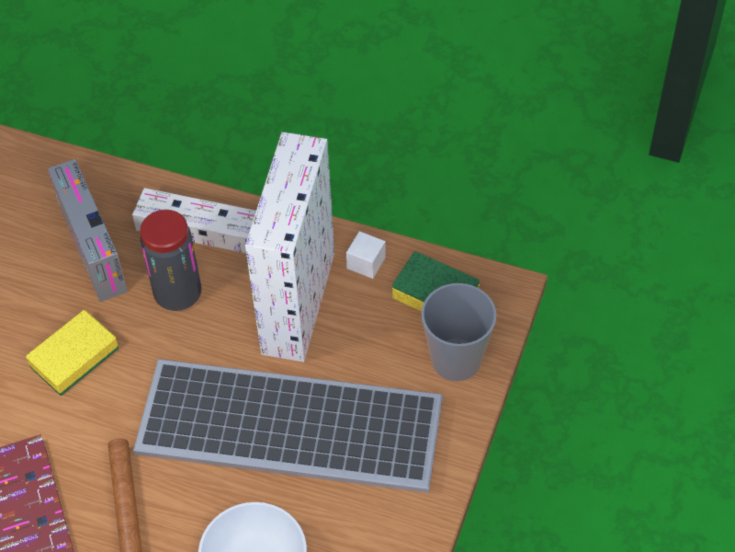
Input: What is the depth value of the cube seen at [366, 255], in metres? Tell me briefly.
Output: The cube seen at [366, 255] sits about 1.95 m away.
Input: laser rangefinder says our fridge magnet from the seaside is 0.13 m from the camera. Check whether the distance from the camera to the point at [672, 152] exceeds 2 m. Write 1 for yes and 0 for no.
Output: 1
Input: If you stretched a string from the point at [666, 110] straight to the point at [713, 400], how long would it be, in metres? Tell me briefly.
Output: It comes to 0.59 m.
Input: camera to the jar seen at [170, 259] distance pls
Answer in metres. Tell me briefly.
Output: 1.85 m, roughly.
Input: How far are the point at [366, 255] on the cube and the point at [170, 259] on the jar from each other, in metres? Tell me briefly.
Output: Somewhere around 0.26 m.
